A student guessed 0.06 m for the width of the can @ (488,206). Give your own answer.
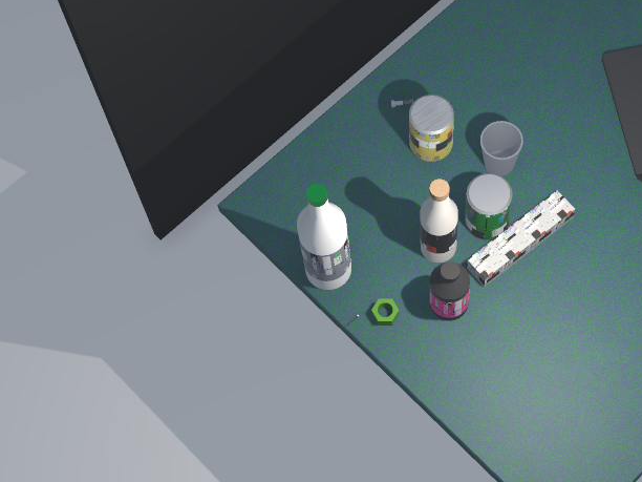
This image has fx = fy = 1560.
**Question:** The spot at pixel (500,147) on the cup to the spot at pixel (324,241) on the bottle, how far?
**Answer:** 0.42 m

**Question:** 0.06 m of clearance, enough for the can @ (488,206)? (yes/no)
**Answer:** no

